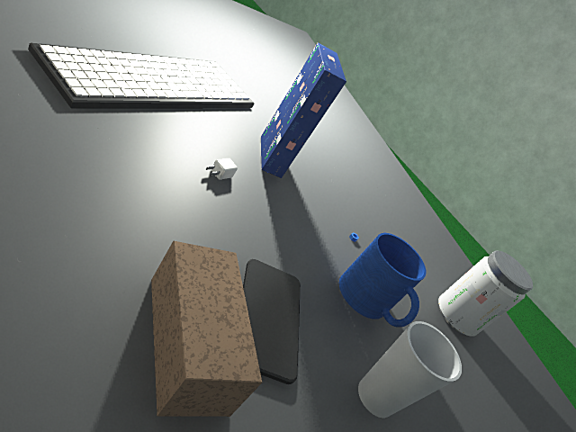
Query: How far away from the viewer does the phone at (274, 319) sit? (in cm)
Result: 55.5
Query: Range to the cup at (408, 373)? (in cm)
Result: 49.3
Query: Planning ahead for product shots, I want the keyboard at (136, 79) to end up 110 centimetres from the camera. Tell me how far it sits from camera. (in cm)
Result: 75
